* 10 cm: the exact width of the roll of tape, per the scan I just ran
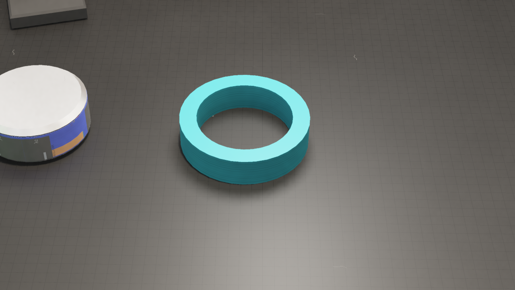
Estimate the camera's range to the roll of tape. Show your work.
Actual size: about 10.0 cm, as given
Edges: (180, 129), (309, 129)
Apparent size = 309 - 180 = 129 px
Focal length: about 910 px
Distance = focal length * actual size / apparent size = 910 * 10.0 / 129 = 70.5 cm
